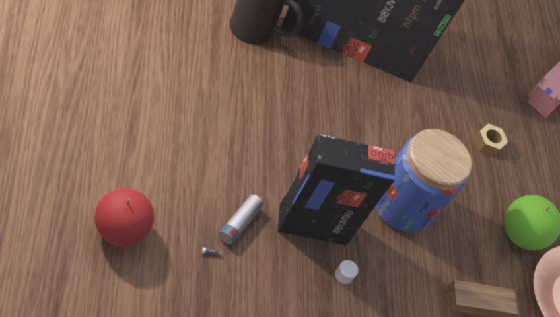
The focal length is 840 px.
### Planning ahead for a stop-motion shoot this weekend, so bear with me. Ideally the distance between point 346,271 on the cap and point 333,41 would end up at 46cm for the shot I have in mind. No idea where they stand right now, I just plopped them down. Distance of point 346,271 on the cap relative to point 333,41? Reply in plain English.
About 37.3cm.

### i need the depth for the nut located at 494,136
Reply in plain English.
Depth: 122.9cm.

